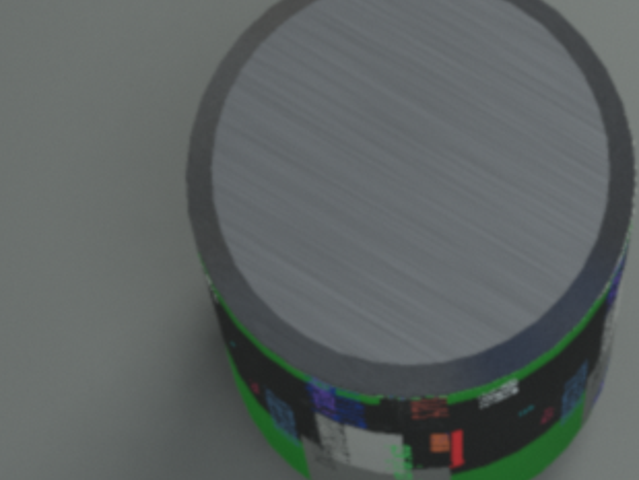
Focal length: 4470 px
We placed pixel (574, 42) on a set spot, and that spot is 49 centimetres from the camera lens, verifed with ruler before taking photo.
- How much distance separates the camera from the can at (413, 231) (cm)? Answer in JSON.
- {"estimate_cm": 48.5}
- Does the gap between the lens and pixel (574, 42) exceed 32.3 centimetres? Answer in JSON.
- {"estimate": true}
